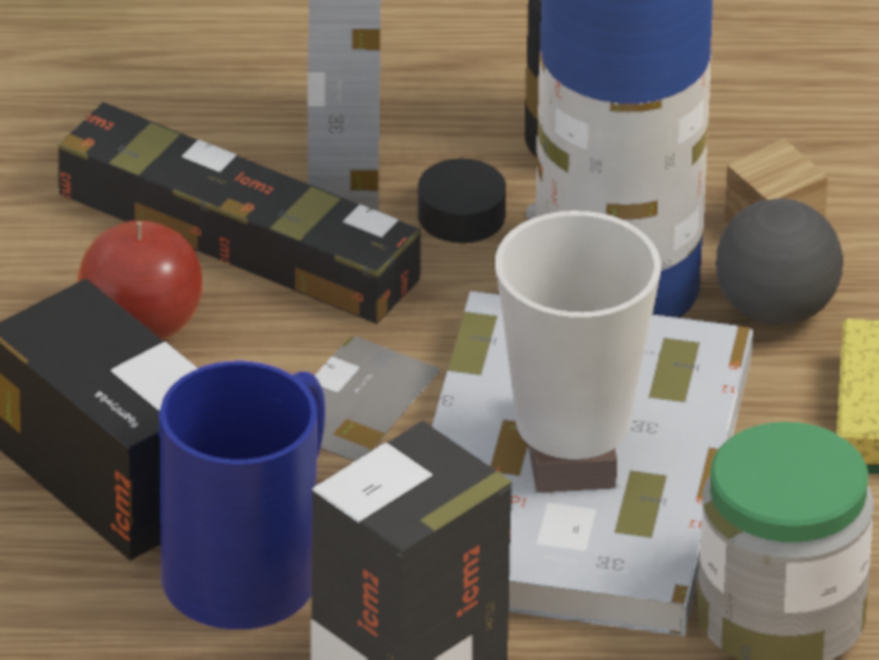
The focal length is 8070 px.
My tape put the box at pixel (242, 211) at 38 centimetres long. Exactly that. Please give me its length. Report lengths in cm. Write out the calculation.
Actual size: about 38.0 cm, as given
So the length is 38.0 cm.
